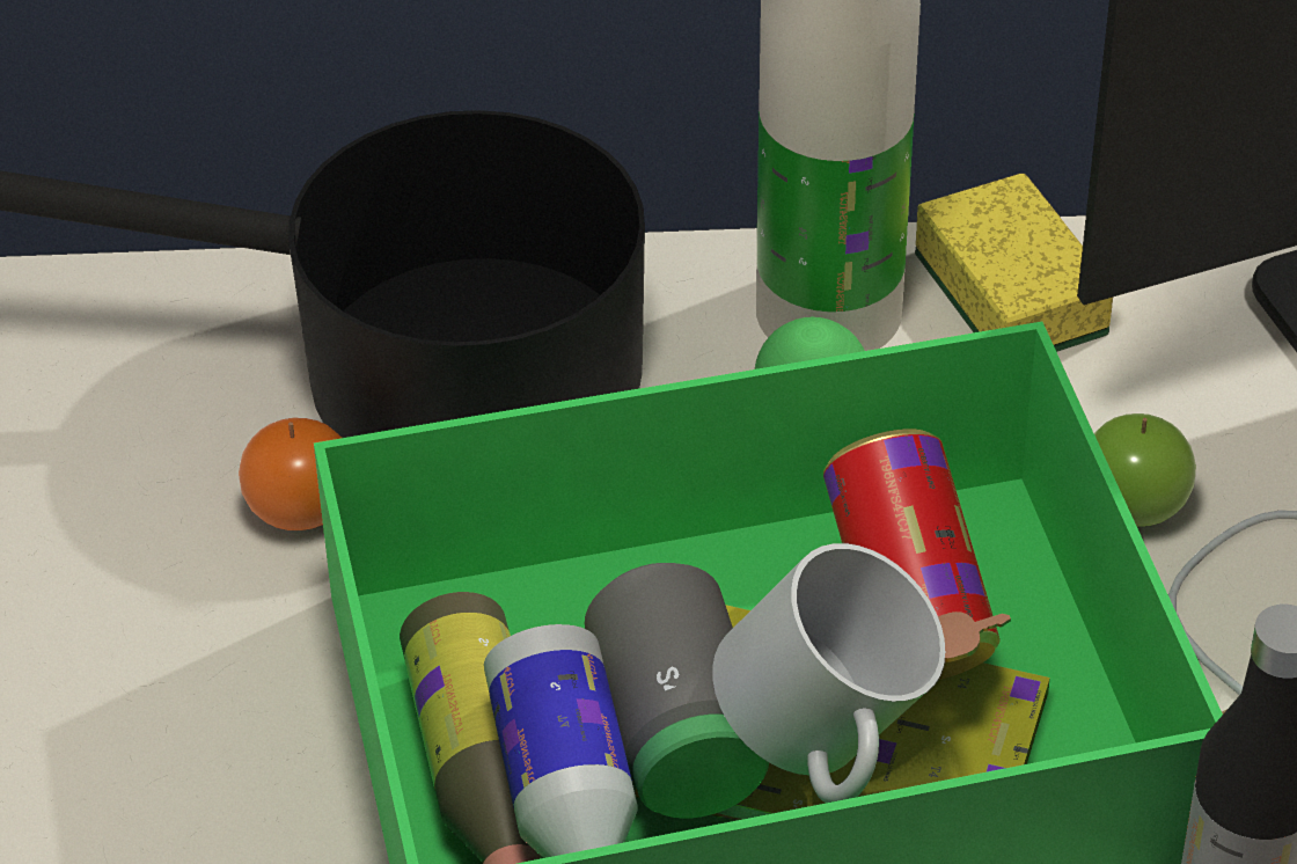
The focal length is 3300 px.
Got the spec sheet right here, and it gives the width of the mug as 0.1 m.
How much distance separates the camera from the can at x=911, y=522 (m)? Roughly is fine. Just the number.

1.9

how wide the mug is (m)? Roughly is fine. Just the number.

0.1

